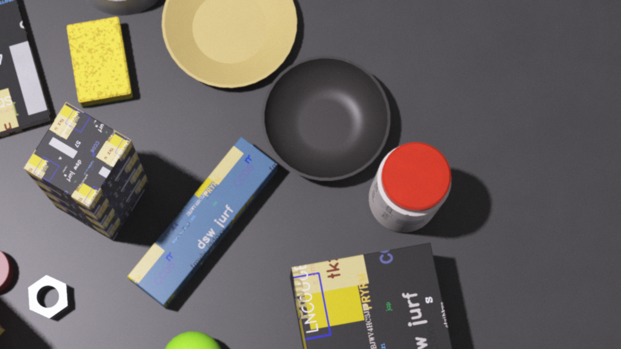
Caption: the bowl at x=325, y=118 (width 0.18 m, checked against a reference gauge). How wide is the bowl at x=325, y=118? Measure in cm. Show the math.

Physical size ≈ 18.0 cm, as given
Answer: 18.0 cm
